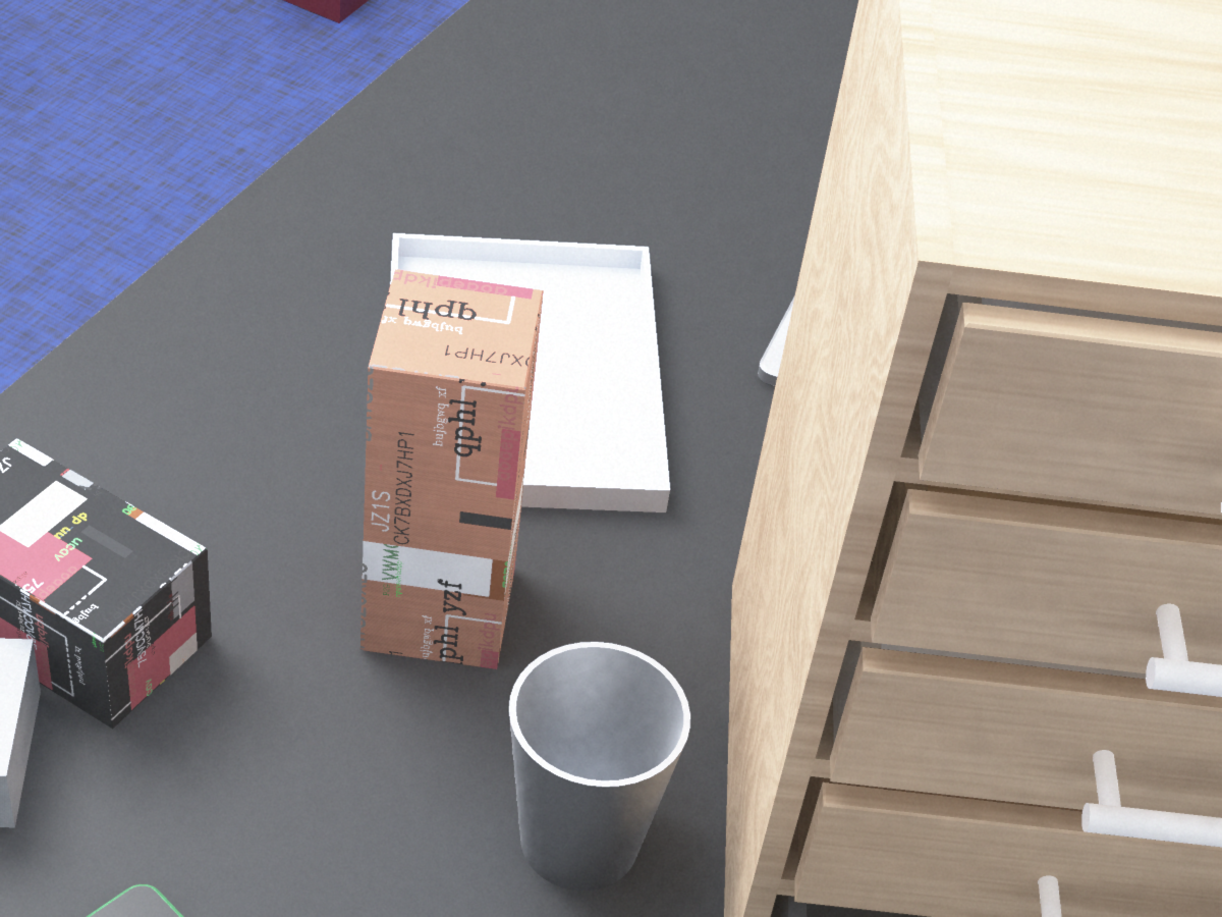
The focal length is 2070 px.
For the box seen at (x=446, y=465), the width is 75 millimetres.
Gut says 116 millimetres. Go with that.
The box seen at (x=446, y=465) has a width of 75 millimetres.
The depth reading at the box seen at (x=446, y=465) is 977 millimetres.
